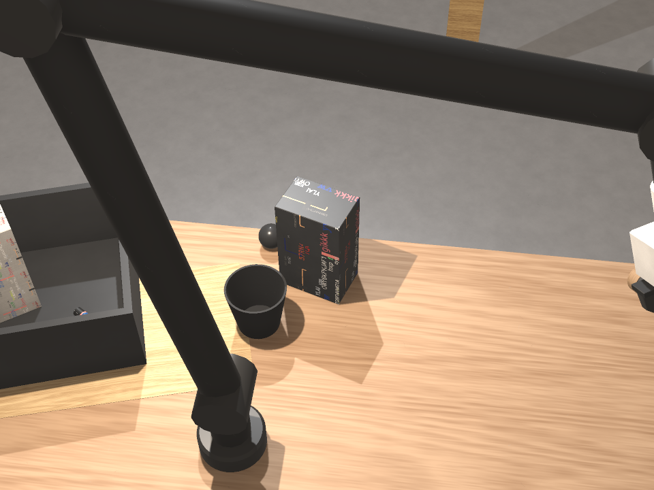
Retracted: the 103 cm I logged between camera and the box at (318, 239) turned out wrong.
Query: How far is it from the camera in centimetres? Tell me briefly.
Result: In camera coordinates, the box at (318, 239) has a depth of 128 cm.
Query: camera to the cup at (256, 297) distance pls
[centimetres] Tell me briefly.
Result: The cup at (256, 297) has a depth from the camera of 135.5 cm.
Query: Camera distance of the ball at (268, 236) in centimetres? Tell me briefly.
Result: The camera sees the ball at (268, 236) at a depth of 141.6 cm.
